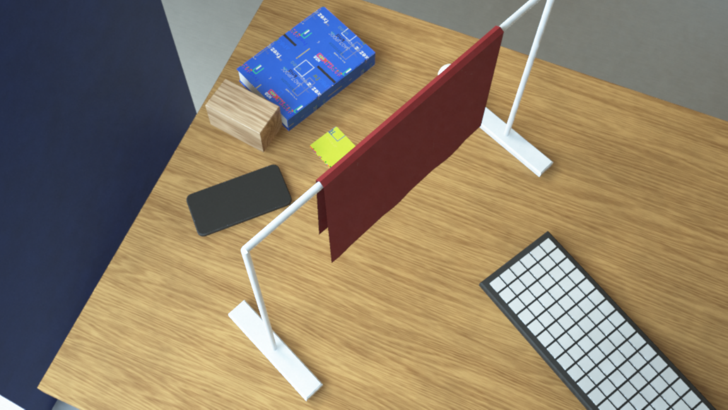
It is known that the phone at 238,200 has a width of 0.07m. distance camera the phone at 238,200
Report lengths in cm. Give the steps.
Real size = 7.0 cm (from the question)
Endpoints: (231, 179), (246, 221)
Apparent size = √((246 - 231)² + (221 - 179)²) = 45 px
Focal length ≈ 850 px
Distance from the camera = focal length × real size / apparent size = 850 × 7.0 / 45 = 132.2 cm
